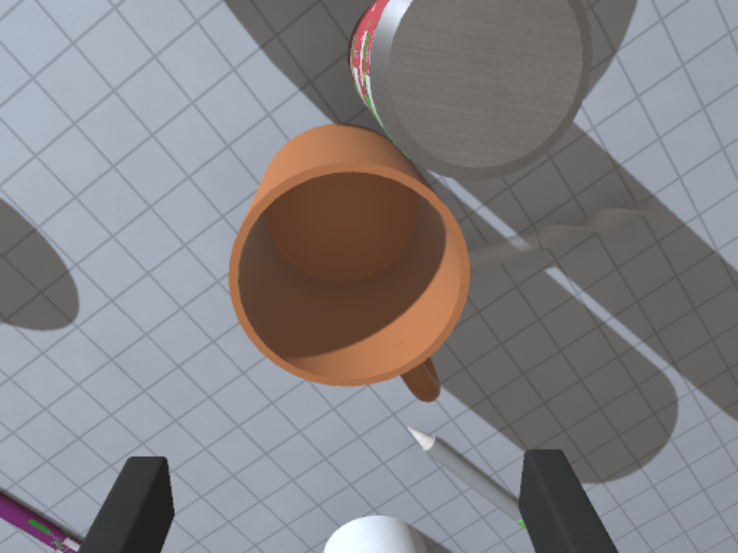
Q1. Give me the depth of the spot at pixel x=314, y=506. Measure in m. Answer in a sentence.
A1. Seen from the camera, the spot at pixel x=314, y=506 lies at a depth of 0.346 m.

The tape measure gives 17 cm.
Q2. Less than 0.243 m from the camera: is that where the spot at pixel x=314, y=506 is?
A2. yes

